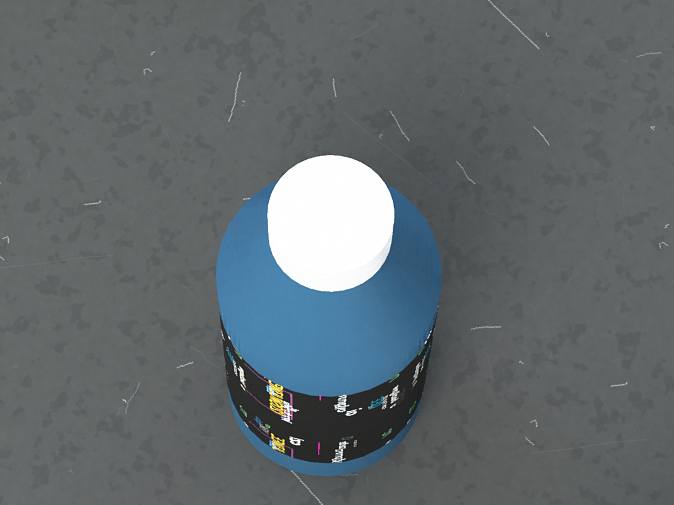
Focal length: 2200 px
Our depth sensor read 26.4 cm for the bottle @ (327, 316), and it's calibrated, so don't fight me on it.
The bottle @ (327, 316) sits 26.4 cm from the camera.
